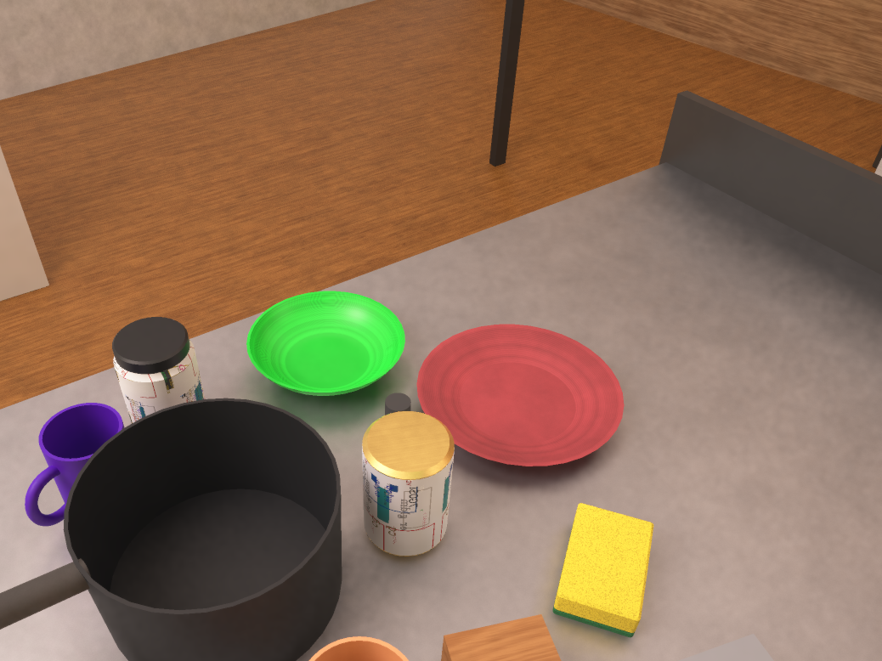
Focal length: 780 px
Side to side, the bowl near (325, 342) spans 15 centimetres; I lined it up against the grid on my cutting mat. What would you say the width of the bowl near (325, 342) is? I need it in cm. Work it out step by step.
Physical size = 15.0 cm, as given
There's nothing to calculate: the width is 15.0 cm.
